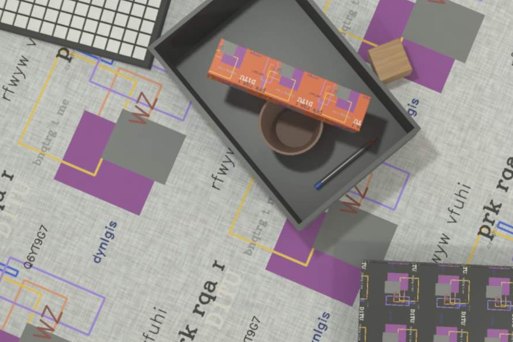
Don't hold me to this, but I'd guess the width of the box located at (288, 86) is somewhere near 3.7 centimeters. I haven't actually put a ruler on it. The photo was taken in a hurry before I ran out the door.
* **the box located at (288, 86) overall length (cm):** 19.9
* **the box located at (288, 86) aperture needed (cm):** 5
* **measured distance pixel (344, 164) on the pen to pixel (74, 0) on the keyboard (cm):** 44
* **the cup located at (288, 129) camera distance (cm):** 120.8
